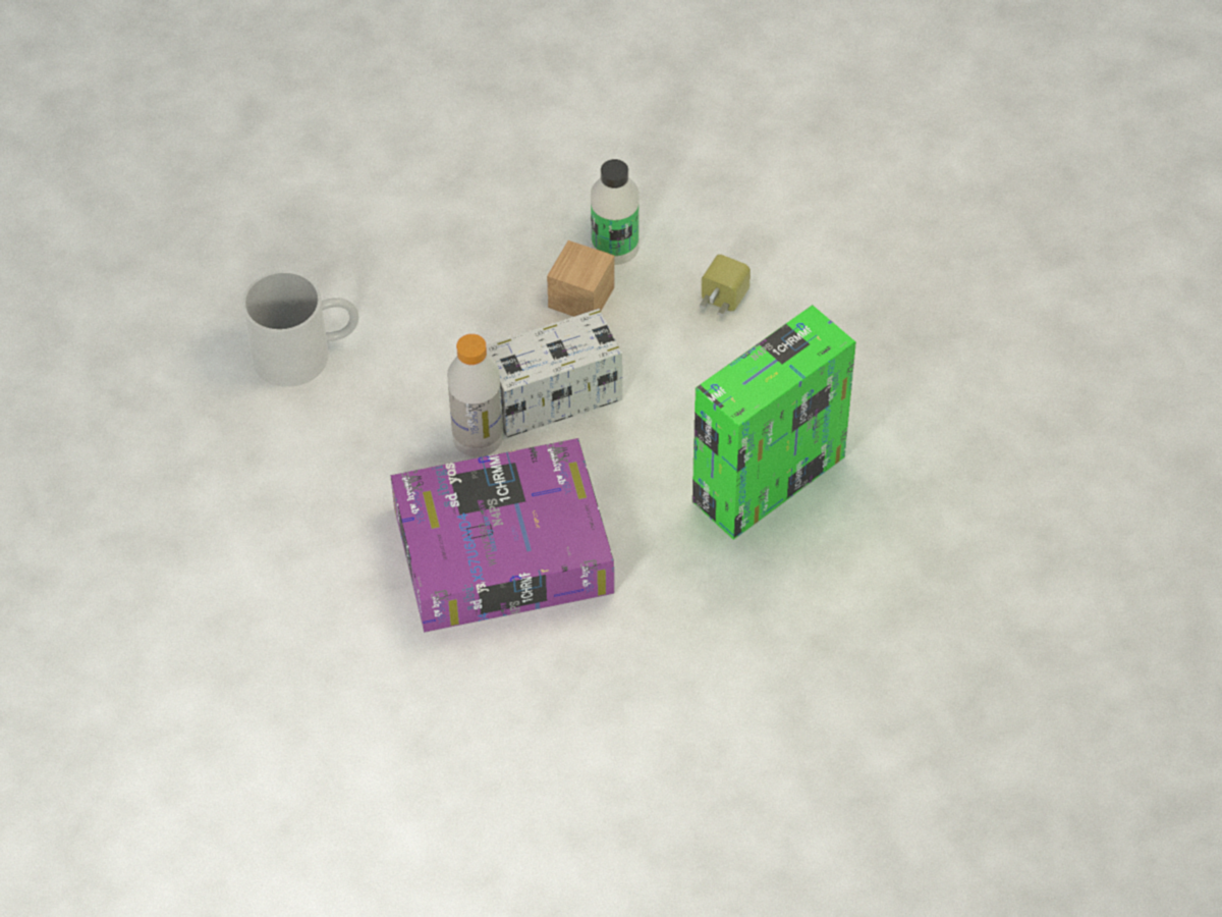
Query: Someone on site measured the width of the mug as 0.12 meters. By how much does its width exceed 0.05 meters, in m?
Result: 0.07 meters
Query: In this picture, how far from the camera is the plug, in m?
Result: Roughly 3.53 meters
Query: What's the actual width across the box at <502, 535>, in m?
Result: Roughly 0.22 meters
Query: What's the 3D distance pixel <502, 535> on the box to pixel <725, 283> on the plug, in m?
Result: Roughly 0.45 meters
